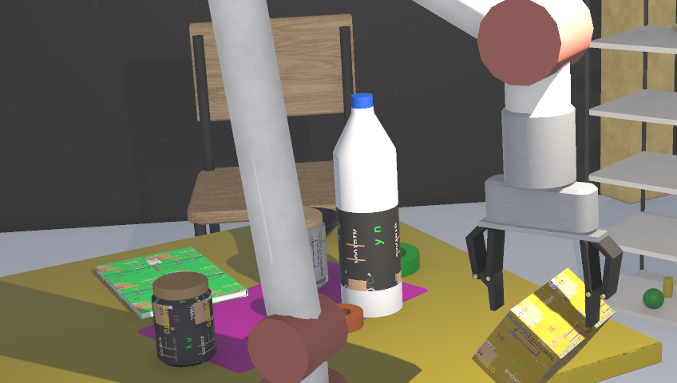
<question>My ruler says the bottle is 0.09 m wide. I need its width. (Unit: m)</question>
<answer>0.09 m</answer>
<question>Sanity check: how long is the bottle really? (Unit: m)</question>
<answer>About 0.33 m</answer>
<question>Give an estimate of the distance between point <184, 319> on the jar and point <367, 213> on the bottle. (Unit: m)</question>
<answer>About 0.31 m</answer>
